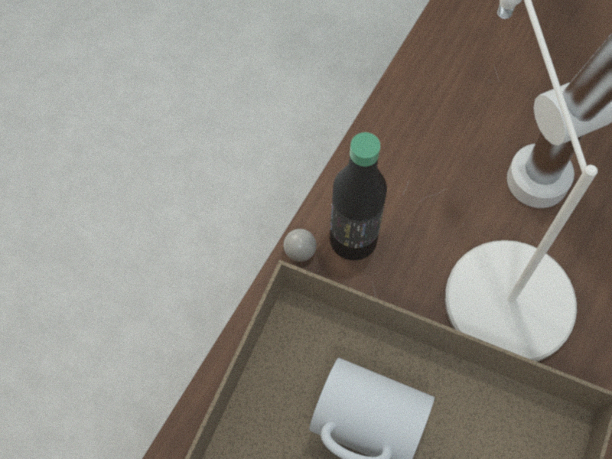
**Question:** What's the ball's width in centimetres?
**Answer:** ~3.9 cm.

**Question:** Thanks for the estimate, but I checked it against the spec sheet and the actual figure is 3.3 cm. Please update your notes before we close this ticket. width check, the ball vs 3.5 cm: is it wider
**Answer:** Nope.

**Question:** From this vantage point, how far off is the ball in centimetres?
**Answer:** ~90.4 cm.

